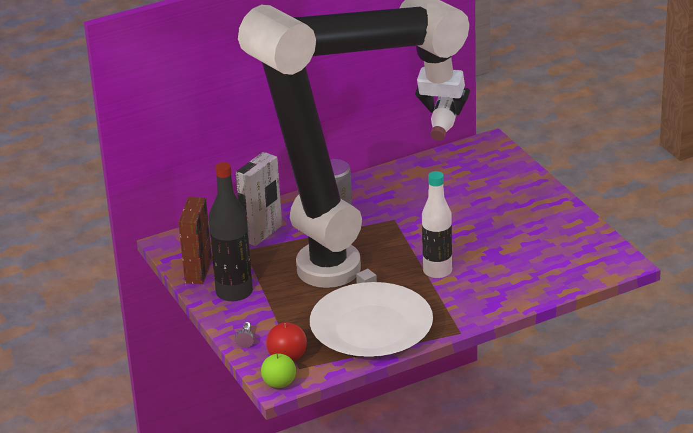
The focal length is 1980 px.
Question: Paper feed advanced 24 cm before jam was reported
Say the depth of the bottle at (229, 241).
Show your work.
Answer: Physical size ≈ 7.4 cm
Endpoints: (210, 233), (247, 230)
Size in pixels = √((247 − 210)² + (233 − 230)²) = 37 px
Depth = focal length × physical size ÷ size in pixels = 1980 × 7.4 ÷ 37 = 396.0 cm
